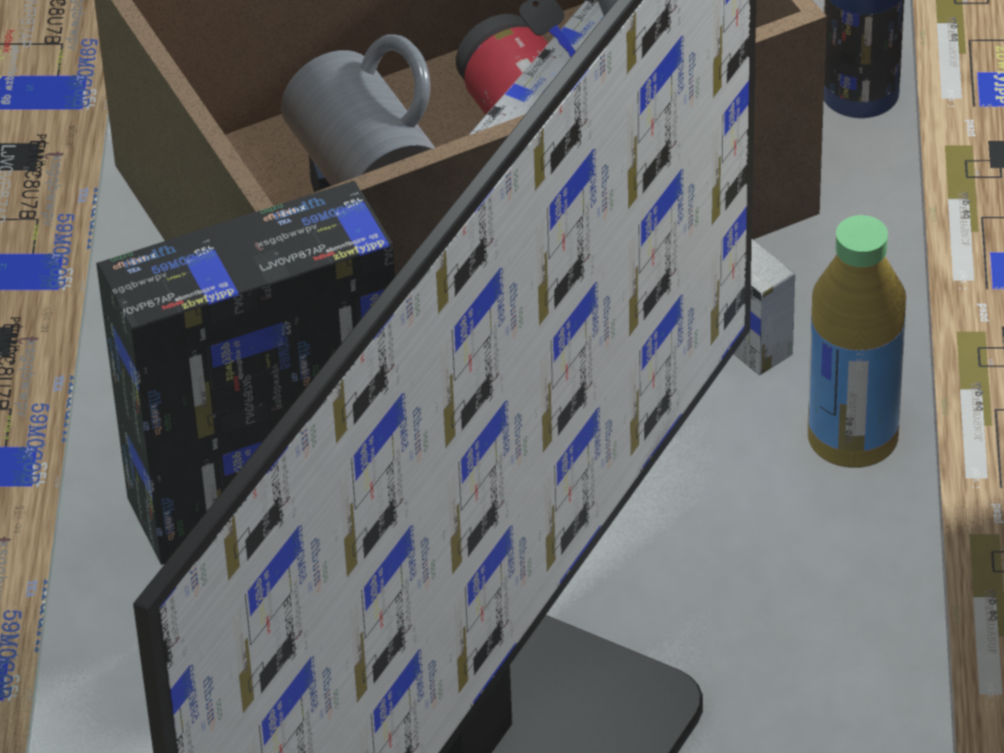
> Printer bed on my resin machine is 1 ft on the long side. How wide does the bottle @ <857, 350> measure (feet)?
~0.2 ft
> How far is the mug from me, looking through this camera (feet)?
~9 ft
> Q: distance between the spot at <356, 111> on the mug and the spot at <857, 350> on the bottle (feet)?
~1.2 ft
